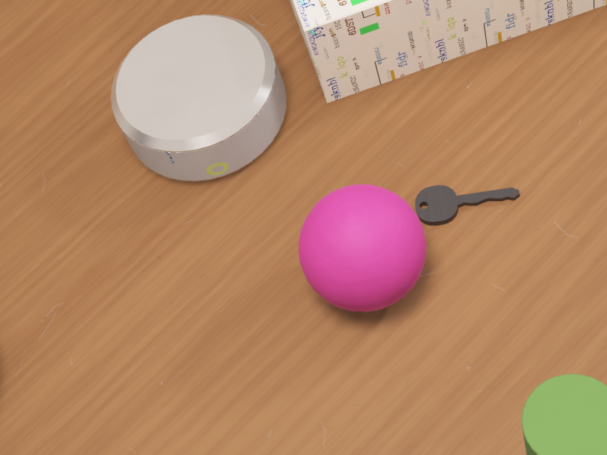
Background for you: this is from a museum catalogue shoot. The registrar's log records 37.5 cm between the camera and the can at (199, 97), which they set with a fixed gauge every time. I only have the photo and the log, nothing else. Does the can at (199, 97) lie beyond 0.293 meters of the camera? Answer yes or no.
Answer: Yes
